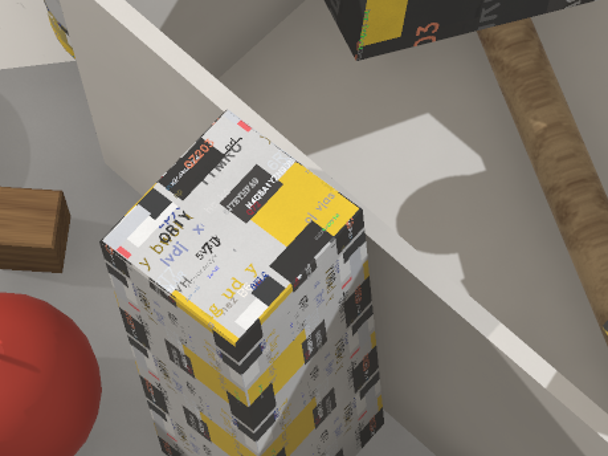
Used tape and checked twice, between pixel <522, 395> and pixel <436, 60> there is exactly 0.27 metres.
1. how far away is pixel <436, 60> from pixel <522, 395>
0.27 metres
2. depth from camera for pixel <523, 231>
1.242 metres
